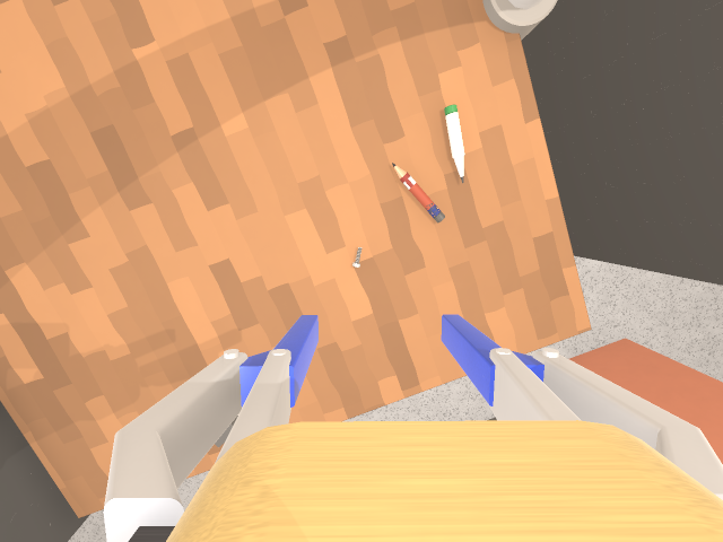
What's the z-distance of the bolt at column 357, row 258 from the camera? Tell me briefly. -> Around 0.45 m.
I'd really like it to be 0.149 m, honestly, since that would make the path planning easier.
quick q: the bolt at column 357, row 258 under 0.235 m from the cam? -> No.
